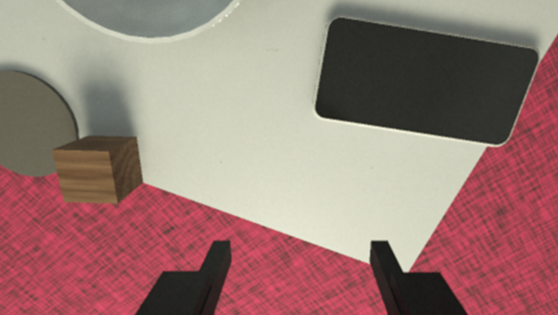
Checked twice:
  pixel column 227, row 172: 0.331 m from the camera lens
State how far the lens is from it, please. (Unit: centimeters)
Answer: 33.1cm
